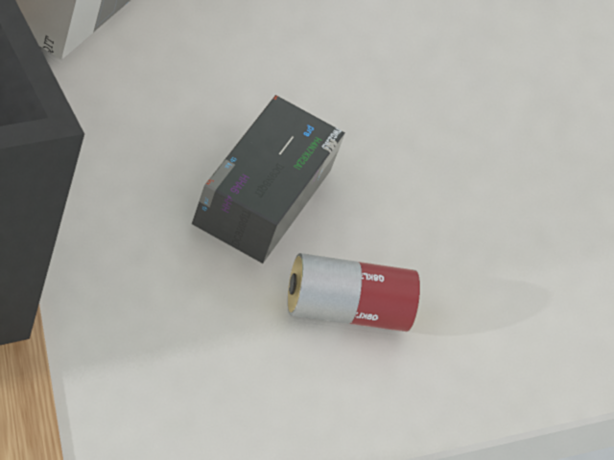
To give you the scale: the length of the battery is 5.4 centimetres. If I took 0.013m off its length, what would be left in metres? 0.041m
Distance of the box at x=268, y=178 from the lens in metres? 0.973m
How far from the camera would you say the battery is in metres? 0.948m
